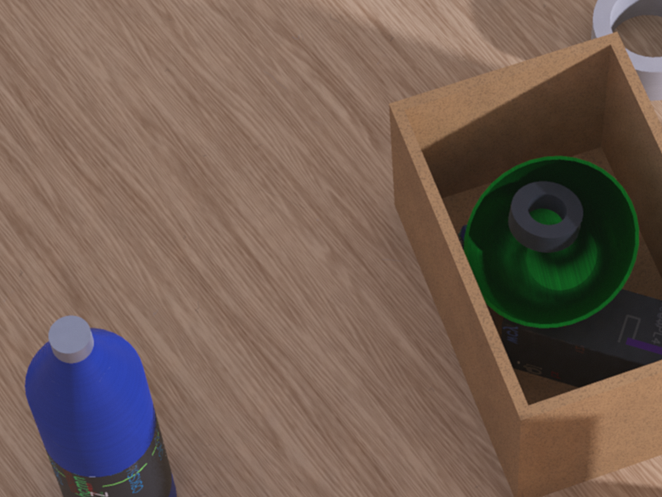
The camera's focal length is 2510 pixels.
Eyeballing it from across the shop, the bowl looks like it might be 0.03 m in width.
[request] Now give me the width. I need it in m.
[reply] About 0.14 m across.
